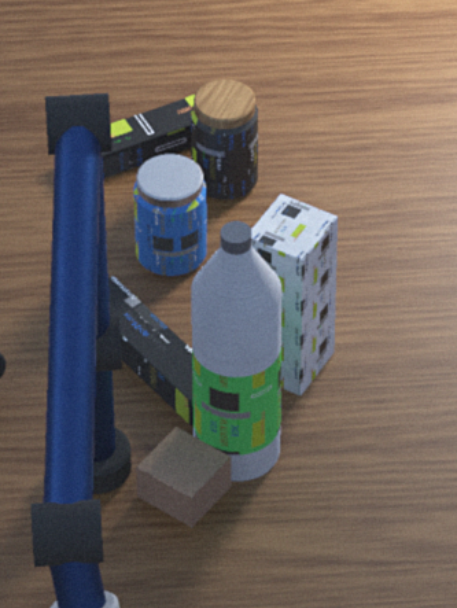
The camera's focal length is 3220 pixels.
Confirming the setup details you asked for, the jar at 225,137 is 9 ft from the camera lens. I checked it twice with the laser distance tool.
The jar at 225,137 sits 9 ft from the camera.
